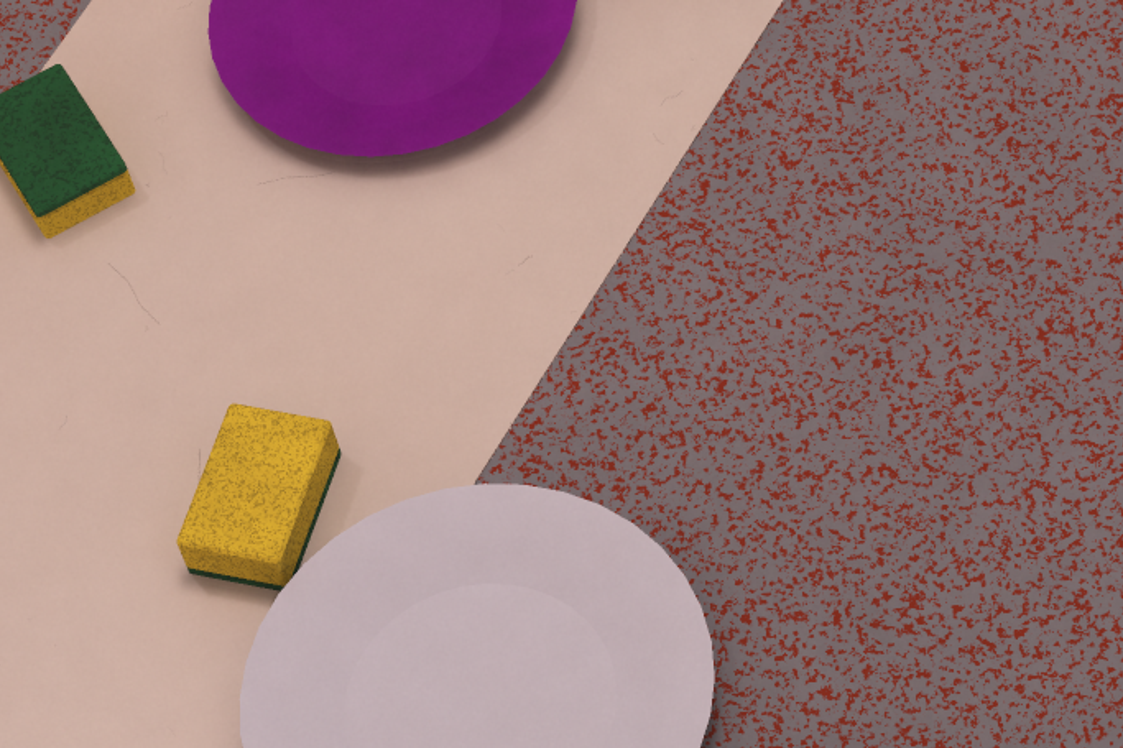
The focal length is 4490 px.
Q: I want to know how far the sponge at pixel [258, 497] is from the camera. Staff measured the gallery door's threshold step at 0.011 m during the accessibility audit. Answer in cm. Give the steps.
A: True size ≈ 10.3 cm
Edge pixels: (228, 580), (289, 415)
Size in the image = √((289 − 228)² + (580 − 415)²) = 176 px
Depth = focal length × true size ÷ size in the image = 4490 × 10.3 ÷ 176 = 262.8 cm
